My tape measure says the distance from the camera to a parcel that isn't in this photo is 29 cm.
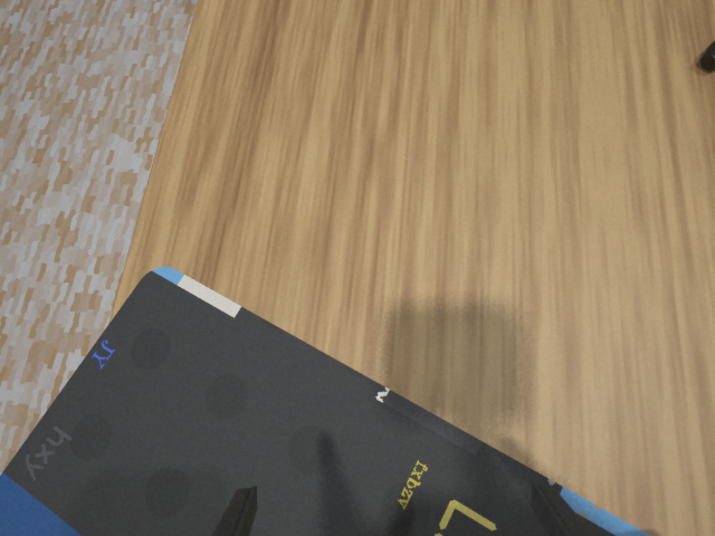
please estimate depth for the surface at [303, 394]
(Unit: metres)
0.215
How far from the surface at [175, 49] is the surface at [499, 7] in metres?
1.533
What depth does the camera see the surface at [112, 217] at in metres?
1.37
